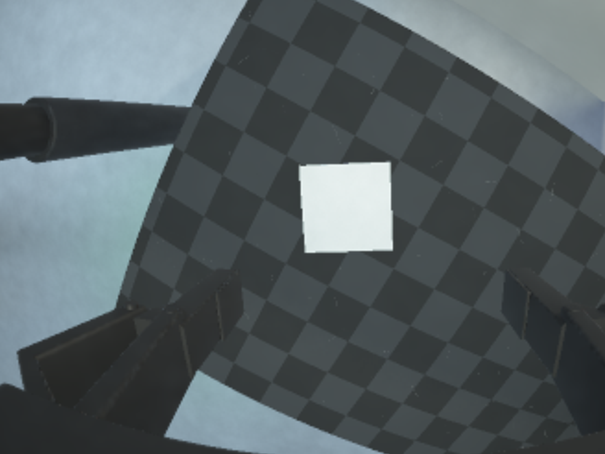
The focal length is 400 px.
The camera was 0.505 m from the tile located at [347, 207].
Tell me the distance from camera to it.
0.505 m

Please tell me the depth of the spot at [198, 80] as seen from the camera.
1.238 m

